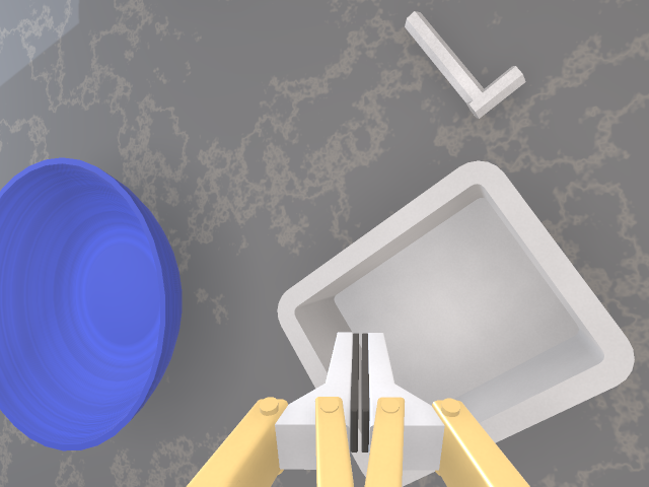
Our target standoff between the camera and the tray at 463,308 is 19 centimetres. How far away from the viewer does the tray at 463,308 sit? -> about 16 centimetres
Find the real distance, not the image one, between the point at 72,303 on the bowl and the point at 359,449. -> about 21 centimetres
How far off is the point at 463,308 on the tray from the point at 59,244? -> about 24 centimetres
